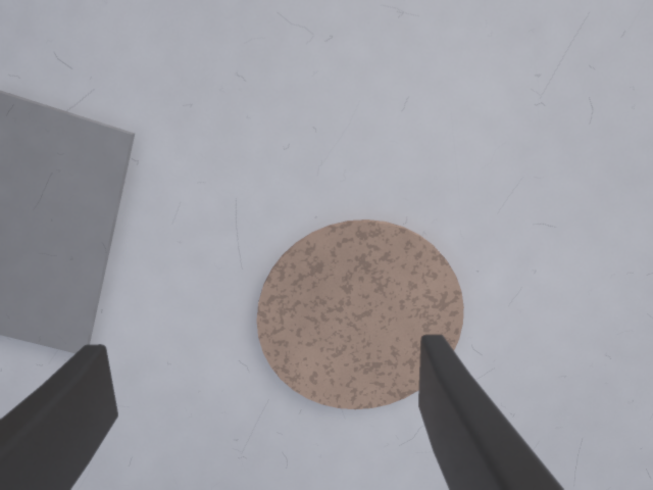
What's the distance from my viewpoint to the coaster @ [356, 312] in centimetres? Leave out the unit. 21.3
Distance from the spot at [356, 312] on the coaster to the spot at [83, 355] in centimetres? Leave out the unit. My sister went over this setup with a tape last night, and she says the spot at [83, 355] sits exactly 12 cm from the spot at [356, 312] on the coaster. 12
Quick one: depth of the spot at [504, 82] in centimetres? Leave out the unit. 19.7
